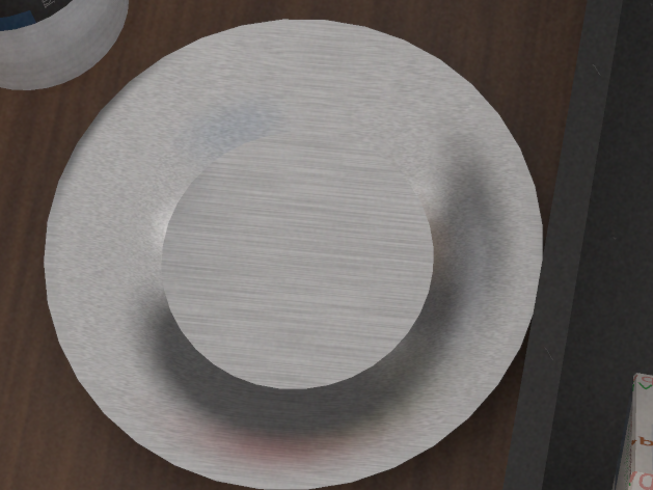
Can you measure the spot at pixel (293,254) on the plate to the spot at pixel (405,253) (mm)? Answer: approx. 33 mm
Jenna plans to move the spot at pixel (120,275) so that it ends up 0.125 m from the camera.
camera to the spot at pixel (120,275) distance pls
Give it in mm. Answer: approx. 513 mm
